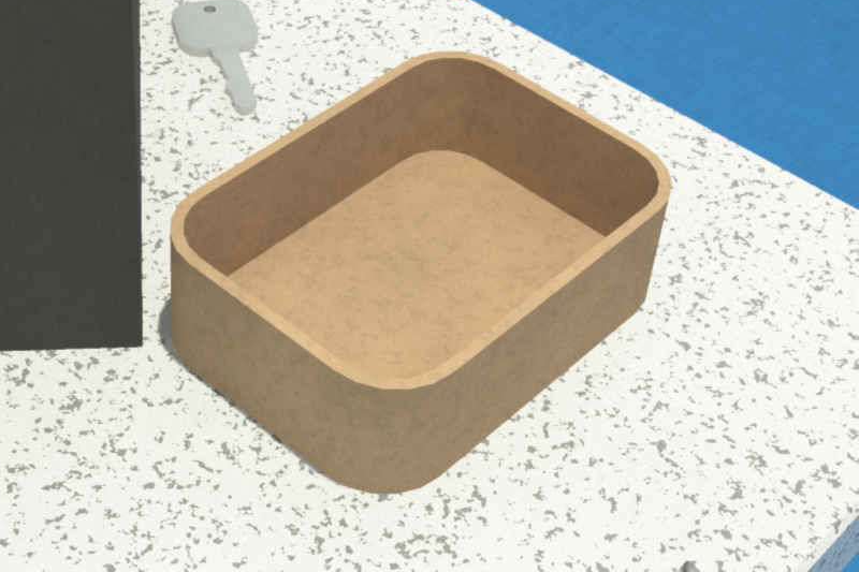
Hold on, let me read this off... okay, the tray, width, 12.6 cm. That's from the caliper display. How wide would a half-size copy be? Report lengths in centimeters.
6.3 cm
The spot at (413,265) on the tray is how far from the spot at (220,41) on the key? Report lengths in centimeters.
approx. 11.6 cm
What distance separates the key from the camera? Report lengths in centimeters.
approx. 54.8 cm
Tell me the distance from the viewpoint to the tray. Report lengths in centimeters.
approx. 47.3 cm
